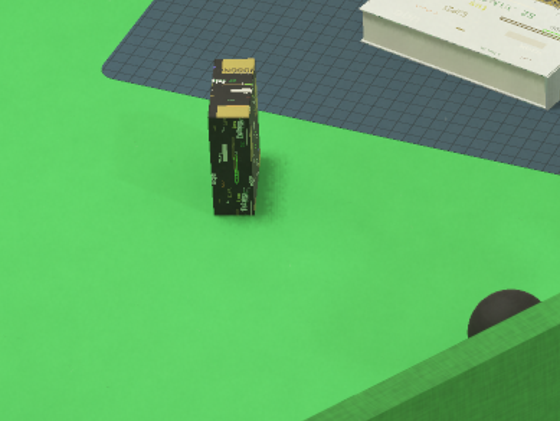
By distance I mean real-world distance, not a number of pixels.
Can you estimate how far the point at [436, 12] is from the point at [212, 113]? Approx. 25 centimeters
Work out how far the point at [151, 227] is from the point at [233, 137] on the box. Approx. 9 centimeters
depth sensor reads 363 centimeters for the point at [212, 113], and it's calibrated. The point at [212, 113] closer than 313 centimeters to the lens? Nope
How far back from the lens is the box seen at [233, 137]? Approx. 364 centimeters
